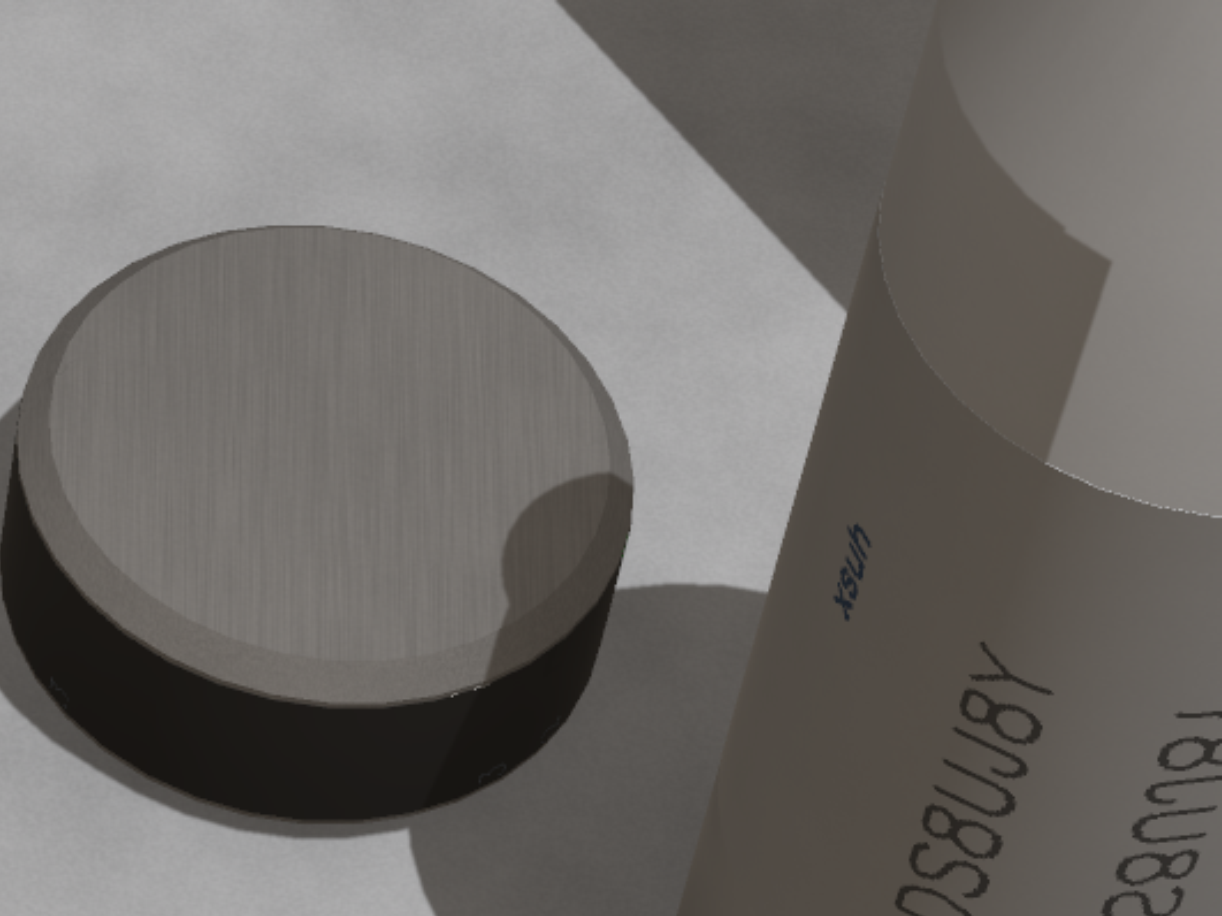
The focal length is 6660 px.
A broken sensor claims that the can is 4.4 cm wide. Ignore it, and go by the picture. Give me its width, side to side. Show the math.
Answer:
Distance from the camera ≈ 90.0 cm
Edges: (11, 481), (617, 568)
Apparent span = √((617 - 11)² + (568 - 481)²) = 612 px
Actual span = distance from the camera · apparent span / focal length = 90.0 · 612 / 6660 = 8.3 cm
